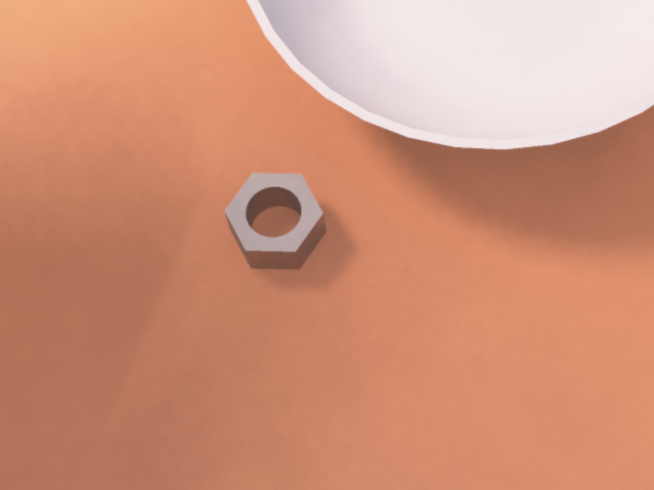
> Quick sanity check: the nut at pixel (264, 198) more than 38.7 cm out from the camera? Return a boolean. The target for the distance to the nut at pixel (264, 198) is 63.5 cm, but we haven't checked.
true
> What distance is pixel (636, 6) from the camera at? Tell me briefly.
57.5 cm from the camera.
